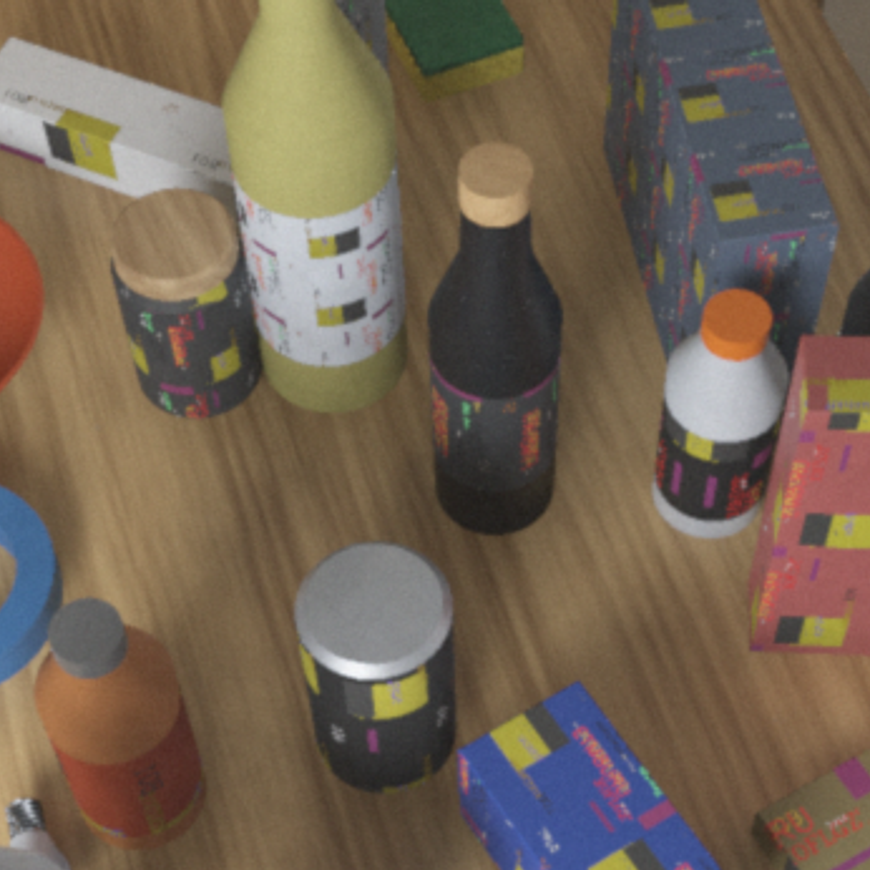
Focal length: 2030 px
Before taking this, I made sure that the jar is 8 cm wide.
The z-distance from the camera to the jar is 125 cm.
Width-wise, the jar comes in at 8 cm.
